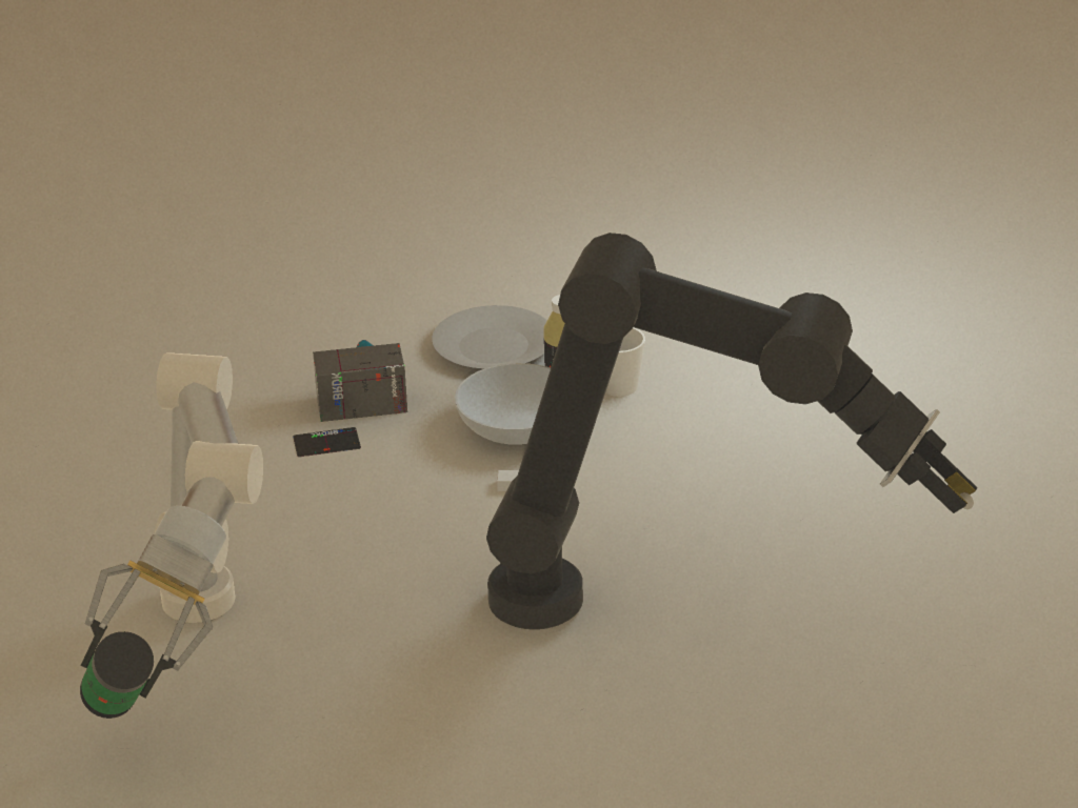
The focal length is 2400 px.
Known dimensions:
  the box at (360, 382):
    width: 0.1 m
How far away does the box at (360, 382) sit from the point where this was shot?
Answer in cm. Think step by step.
Physical size ~ 10.0 cm (as stated)
Edges: (315, 387), (404, 377)
Apparent size = sqrt((404 - 315)**2 + (387 - 377)**2) = 90 px
Depth = focal length * physical size / apparent size = 2400 * 10.0 / 90 = 266.7 cm
